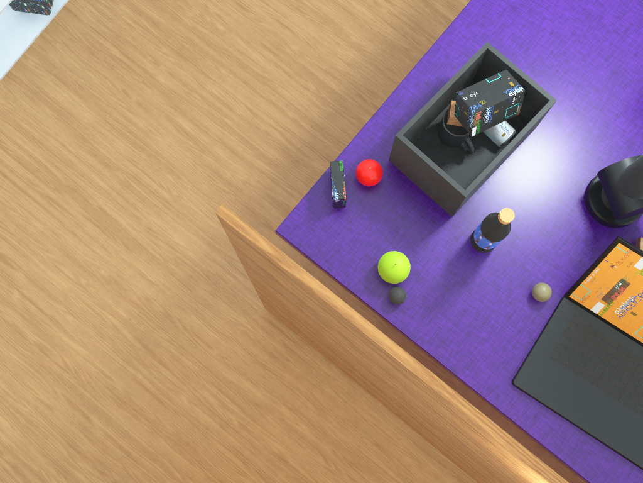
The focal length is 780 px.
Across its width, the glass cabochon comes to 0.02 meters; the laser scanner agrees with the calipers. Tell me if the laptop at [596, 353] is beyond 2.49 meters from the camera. No
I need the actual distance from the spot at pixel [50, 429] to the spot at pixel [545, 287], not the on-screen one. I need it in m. 1.61
